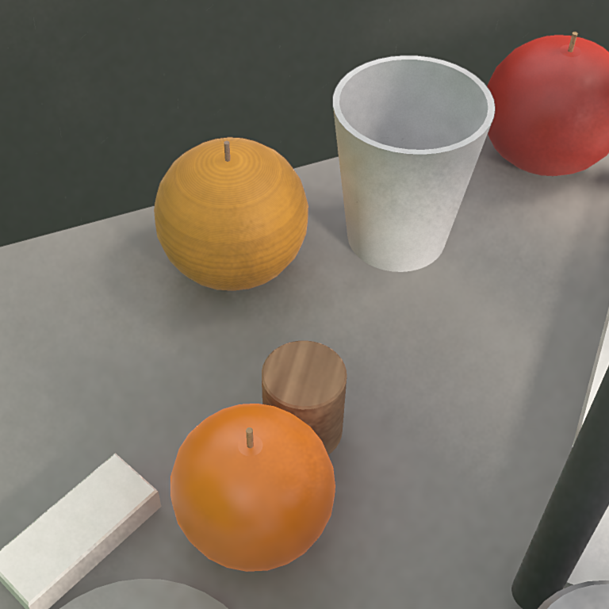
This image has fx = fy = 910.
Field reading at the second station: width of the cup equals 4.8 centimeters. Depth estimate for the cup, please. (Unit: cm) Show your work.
Actual size ≈ 4.8 cm (your figure)
Opposite edges: (336, 136), (467, 185)
Size in the image = √((467 - 336)² + (185 - 136)²) = 140 px
Distance from the camera = focal length × actual size / size in the image = 910 × 4.8 / 140 = 31.2 cm
